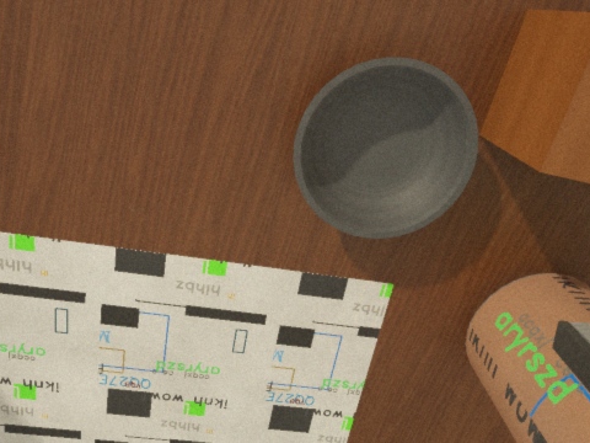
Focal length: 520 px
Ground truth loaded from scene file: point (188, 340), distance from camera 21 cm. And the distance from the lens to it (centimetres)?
21
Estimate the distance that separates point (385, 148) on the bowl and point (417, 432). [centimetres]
14
